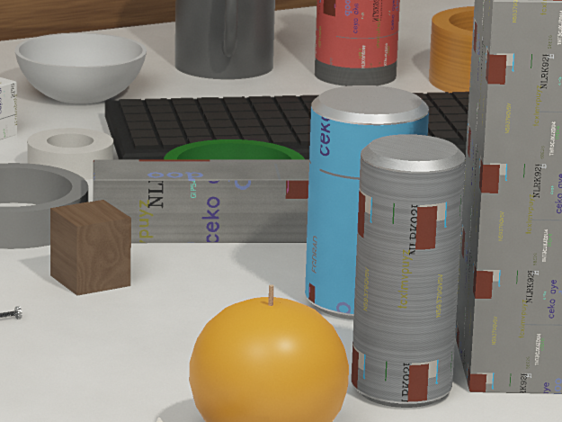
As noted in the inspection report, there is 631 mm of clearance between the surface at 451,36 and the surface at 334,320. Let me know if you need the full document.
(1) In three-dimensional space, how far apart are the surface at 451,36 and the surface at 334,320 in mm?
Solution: 631 mm
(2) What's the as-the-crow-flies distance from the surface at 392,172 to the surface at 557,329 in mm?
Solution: Around 172 mm
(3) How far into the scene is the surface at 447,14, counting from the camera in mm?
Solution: Around 2300 mm
